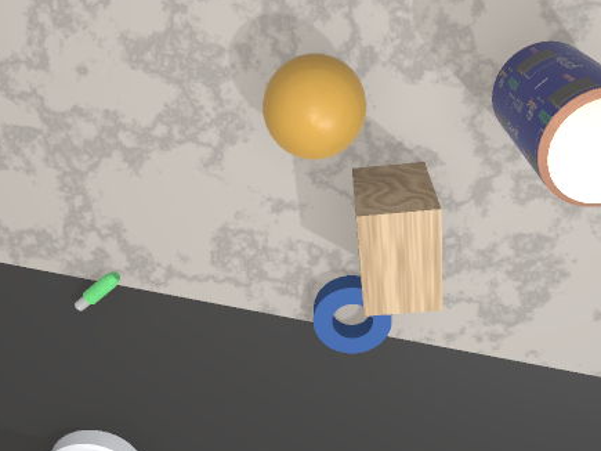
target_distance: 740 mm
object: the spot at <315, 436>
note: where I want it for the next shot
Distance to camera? approximately 610 mm
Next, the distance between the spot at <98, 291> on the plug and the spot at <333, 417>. approximately 232 mm
